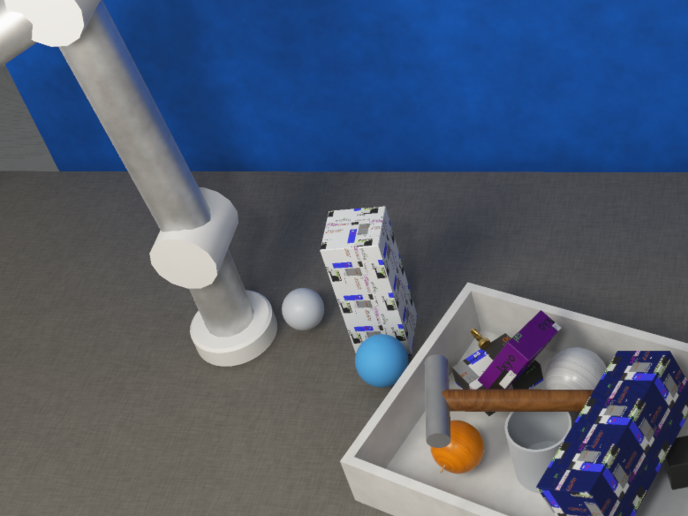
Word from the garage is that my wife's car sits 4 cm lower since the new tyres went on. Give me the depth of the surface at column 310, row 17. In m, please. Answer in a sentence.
The surface at column 310, row 17 is at a depth of 2 meters.
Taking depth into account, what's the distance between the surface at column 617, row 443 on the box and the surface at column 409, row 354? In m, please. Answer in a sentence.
The straight-line distance between the surface at column 617, row 443 on the box and the surface at column 409, row 354 is 0.4 meters.
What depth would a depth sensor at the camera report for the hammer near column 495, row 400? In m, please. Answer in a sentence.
The hammer near column 495, row 400 sits 1.41 meters from the camera.
